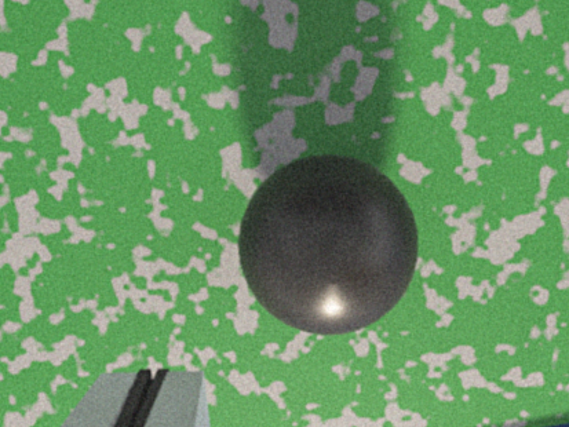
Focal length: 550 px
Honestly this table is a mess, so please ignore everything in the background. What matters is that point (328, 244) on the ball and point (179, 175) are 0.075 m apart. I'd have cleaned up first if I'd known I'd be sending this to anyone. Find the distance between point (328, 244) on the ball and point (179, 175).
Straight line: 0.075 m.
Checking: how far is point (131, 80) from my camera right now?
Depth: 0.189 m.
